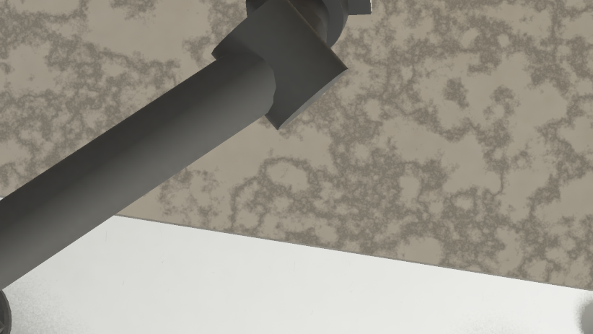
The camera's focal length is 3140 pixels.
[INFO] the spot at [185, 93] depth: 8.3 feet
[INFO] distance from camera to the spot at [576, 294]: 9.7 feet
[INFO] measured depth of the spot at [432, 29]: 12.2 feet
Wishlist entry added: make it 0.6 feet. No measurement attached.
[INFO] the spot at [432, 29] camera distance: 12.2 feet
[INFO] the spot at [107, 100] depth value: 12.2 feet
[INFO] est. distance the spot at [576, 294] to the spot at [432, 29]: 2.7 feet
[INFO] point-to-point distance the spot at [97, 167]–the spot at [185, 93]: 0.3 feet
